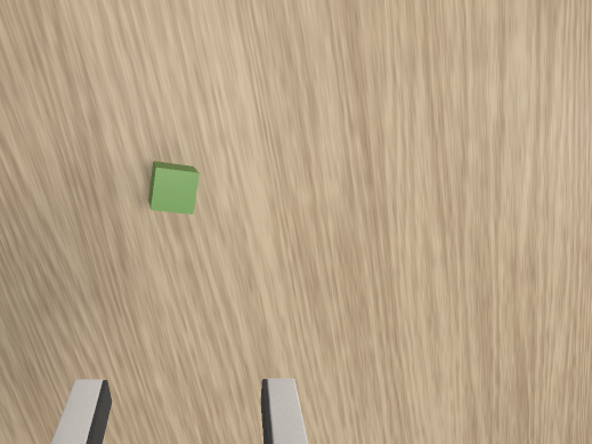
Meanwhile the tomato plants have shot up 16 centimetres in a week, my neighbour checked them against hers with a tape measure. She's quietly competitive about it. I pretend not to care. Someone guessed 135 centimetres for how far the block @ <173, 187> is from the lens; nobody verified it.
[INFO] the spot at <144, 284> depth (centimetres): 43
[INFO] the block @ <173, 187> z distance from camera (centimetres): 38
